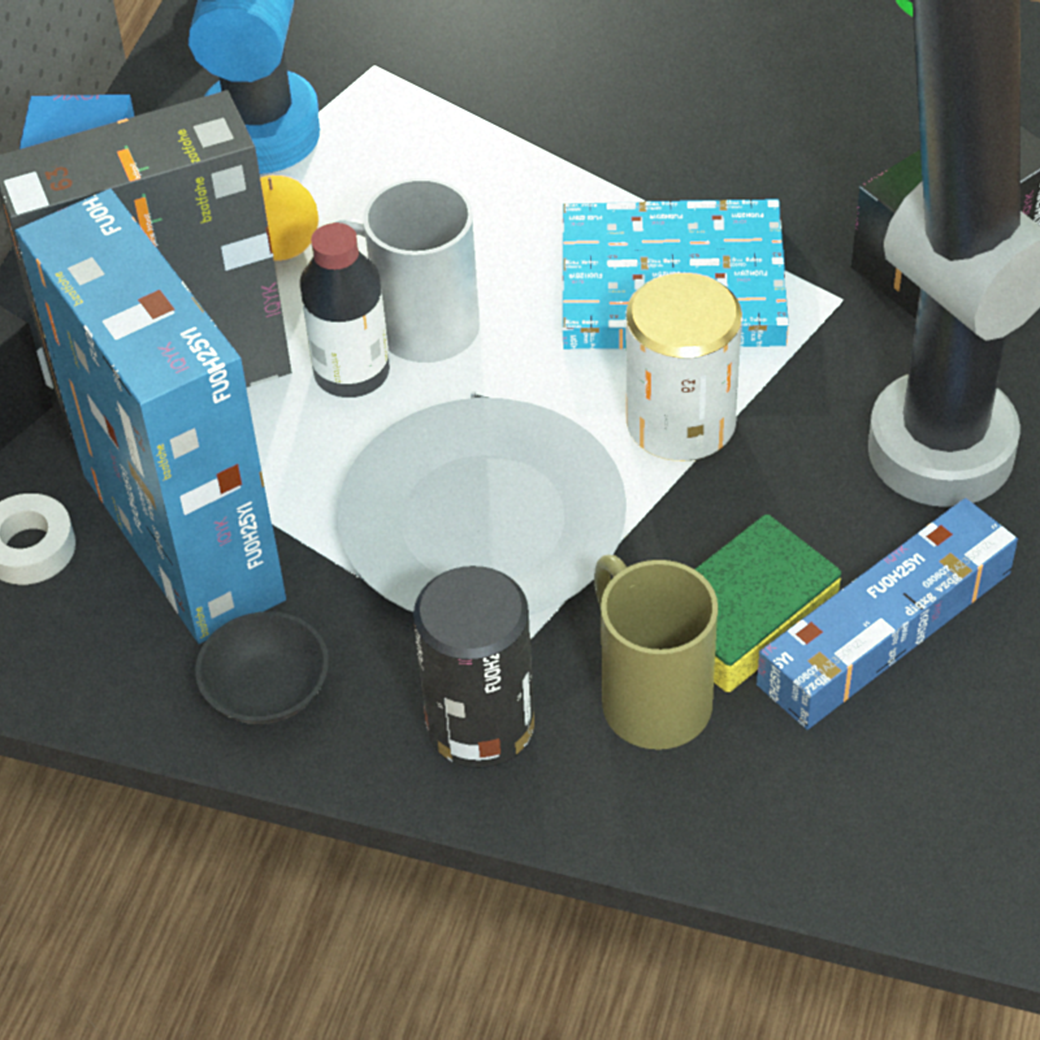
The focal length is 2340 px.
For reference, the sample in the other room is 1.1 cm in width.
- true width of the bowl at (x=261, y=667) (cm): 8
